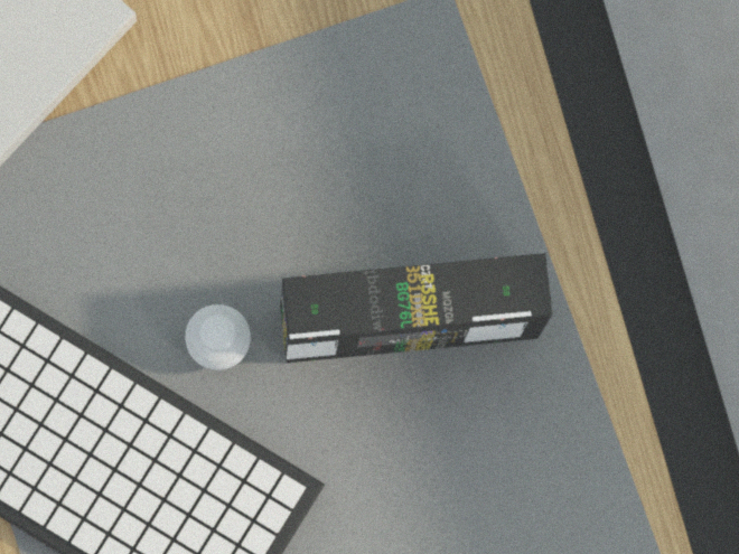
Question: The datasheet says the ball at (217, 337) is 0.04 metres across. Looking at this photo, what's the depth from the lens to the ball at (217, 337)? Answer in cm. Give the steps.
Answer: True size = 4.0 cm (as stated)
Edge pixels: (186, 336), (250, 336)
Apparent size = 250 - 186 = 64 px
Focal length ≈ 2810 px
Distance from the camera = focal length * true size / apparent size = 2810 * 4.0 / 64 = 175.6 cm
